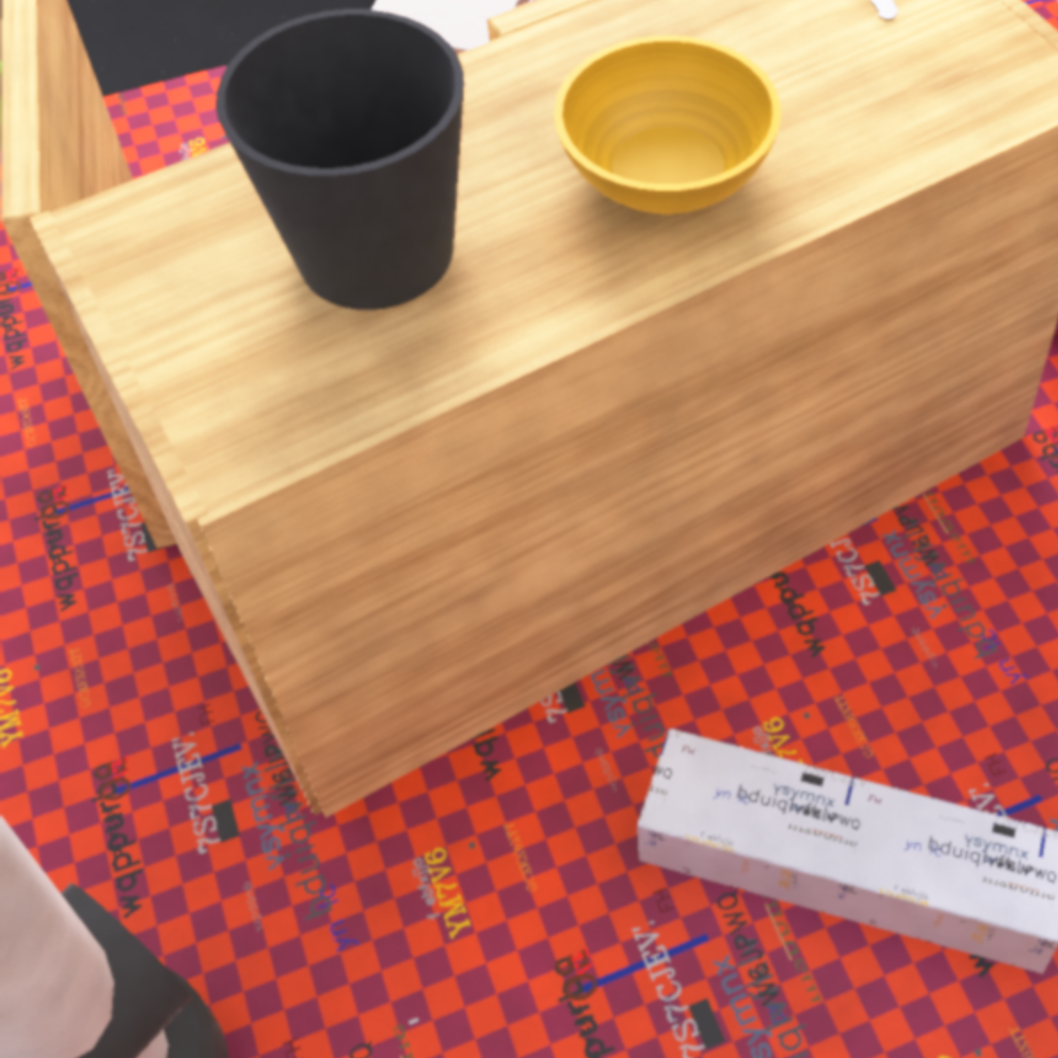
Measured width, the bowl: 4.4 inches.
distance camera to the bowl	33.8 inches
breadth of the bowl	4.4 inches
